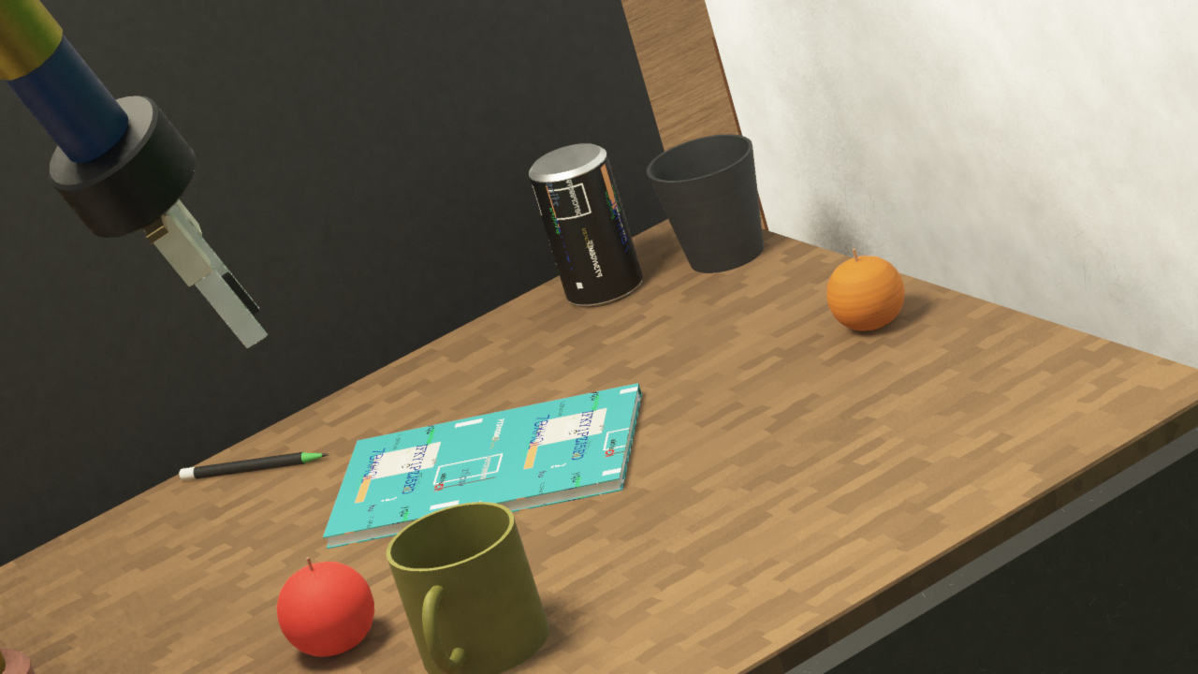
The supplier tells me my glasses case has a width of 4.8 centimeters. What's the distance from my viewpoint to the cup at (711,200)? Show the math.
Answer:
Actual size ~ 7.6 cm
Edges: (665, 213), (757, 195)
Apparent size = sqrt((757 - 665)**2 + (213 - 195)**2) = 94 px
Focal length ~ 3480 px
Distance = focal length * actual size / apparent size = 3480 * 7.6 / 94 = 281.4 cm
